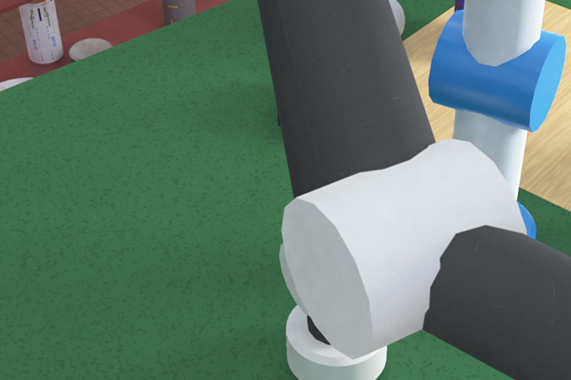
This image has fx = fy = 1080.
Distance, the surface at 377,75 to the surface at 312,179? About 0.297m.
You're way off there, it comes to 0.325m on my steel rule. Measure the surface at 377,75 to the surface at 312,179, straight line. 0.325m.
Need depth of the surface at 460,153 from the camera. About 0.366m.
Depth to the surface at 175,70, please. About 1.137m.
